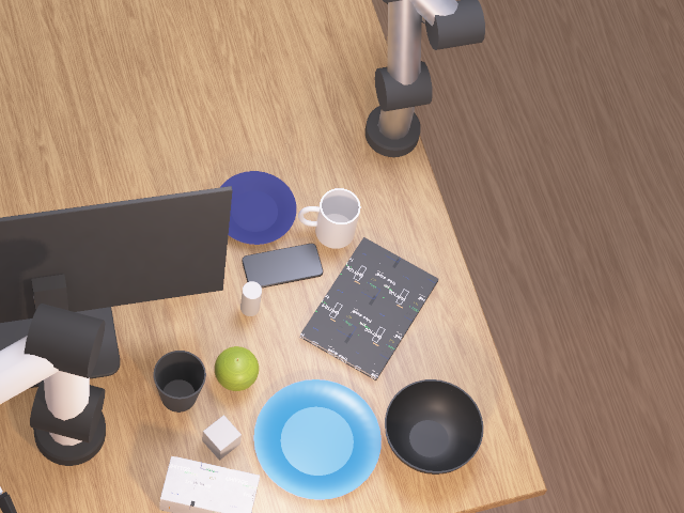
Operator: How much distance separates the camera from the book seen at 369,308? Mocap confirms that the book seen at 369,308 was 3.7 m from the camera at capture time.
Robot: 3.7 m
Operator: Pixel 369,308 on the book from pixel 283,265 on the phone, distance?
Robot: About 0.2 m
